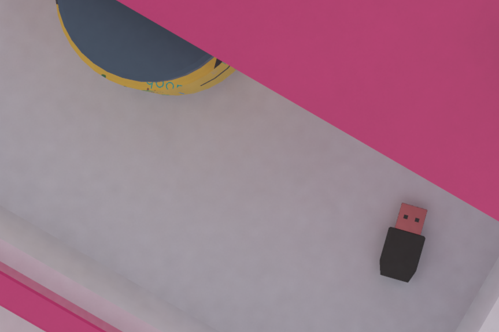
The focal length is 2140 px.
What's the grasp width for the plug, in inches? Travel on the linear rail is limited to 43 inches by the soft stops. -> 0.7 inches
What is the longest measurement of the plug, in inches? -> 1.3 inches
